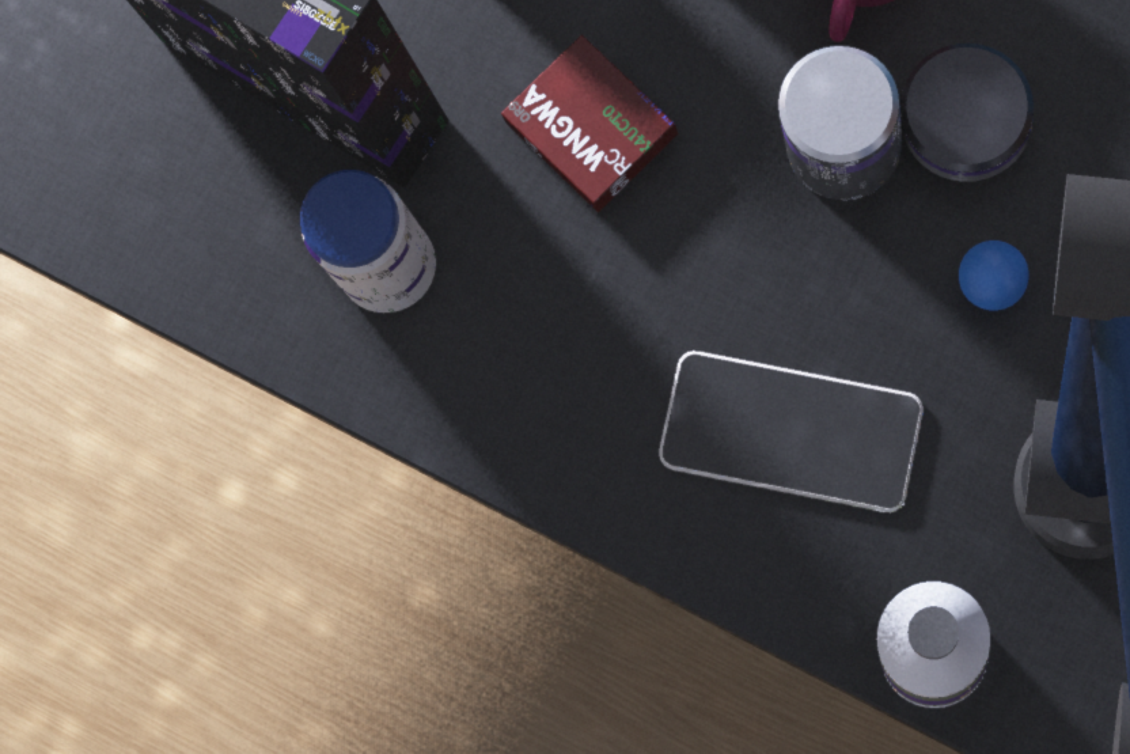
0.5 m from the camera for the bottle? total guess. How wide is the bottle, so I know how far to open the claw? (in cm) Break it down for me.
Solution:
Depth ≈ 193.2 cm
Edges: (878, 644), (989, 644)
Size in the image = 989 - 878 = 111 px
Focal length ≈ 3270 px
Actual size = depth · size in the image / focal length = 193.2 · 111 / 3270 = 6.6 cm
